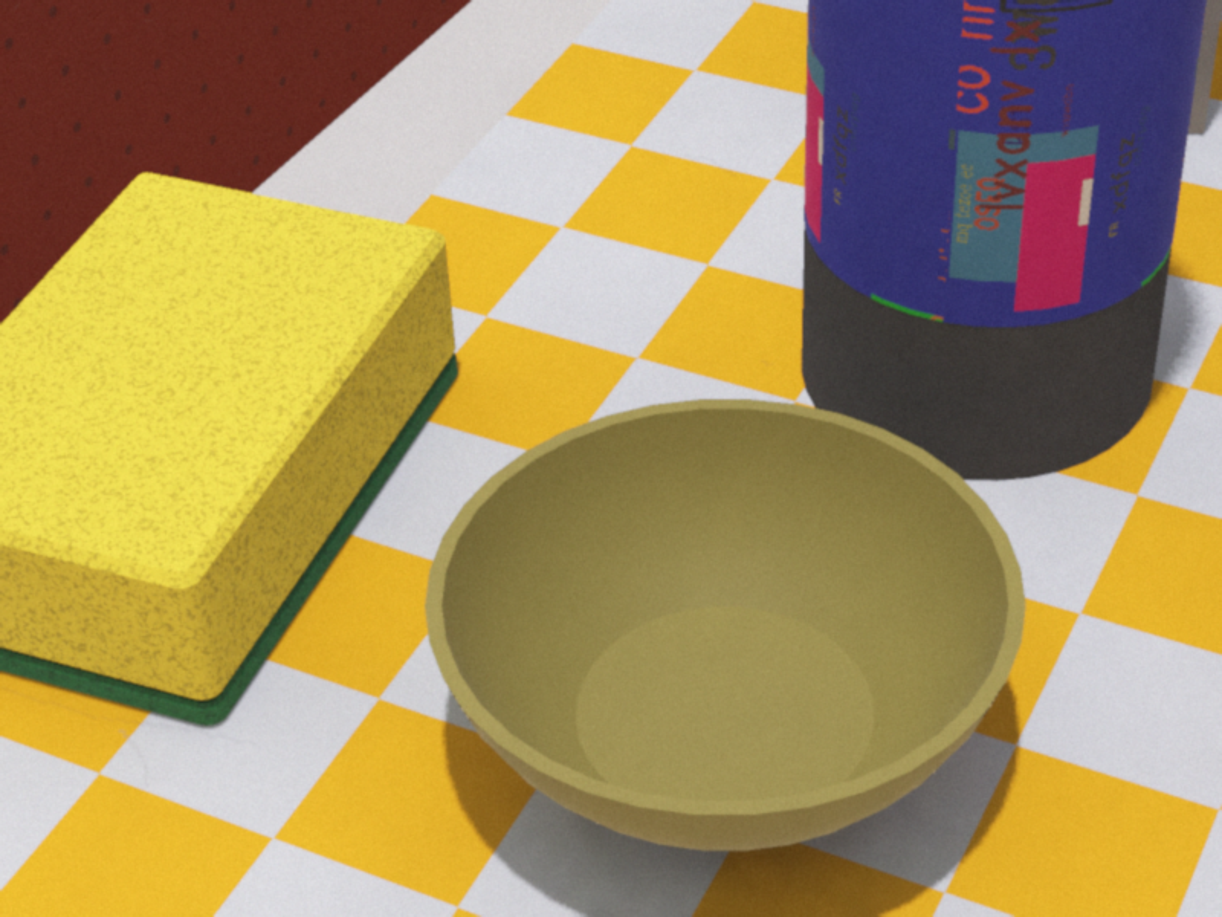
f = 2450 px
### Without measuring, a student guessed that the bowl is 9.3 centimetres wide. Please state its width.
10.3 centimetres

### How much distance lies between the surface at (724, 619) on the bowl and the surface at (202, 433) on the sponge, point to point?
10.6 centimetres

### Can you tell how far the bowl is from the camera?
47.2 centimetres

